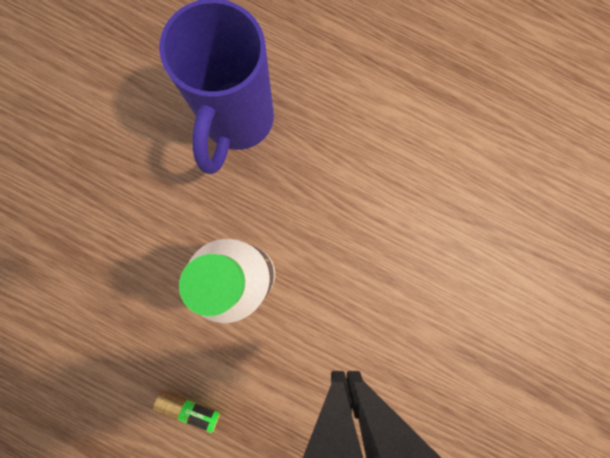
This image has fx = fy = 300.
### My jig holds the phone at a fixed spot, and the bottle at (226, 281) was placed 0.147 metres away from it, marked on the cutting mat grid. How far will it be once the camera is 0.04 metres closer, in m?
0.107

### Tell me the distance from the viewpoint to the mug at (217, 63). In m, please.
0.245

